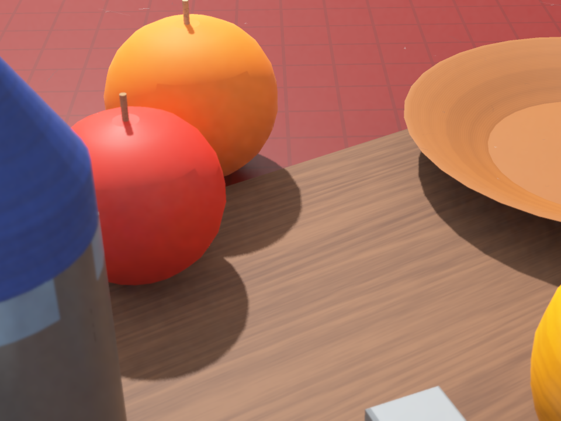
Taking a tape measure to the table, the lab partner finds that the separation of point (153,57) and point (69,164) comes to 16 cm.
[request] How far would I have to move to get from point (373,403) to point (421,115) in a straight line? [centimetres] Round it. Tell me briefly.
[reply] Straight-line distance, point (373,403) to point (421,115): 15 cm.
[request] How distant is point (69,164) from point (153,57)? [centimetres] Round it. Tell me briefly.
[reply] Measured point to point, point (153,57) and point (69,164) are 16 cm apart.
